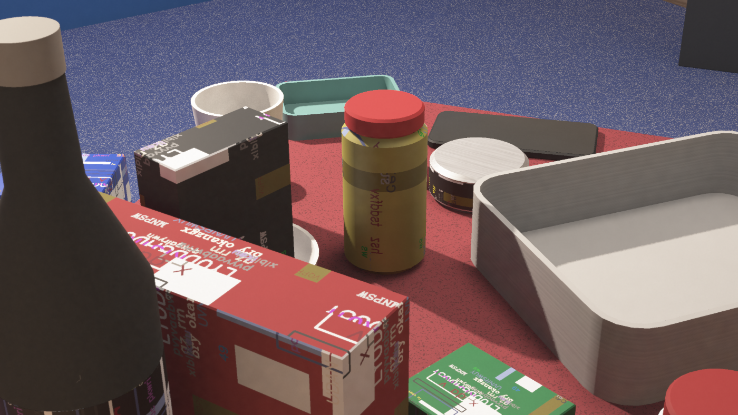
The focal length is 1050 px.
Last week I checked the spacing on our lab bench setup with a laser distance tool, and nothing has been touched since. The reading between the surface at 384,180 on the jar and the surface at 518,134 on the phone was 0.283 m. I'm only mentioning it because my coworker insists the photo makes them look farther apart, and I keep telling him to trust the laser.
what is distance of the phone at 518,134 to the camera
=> 1 m
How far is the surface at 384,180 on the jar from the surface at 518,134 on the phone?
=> 0.283 m
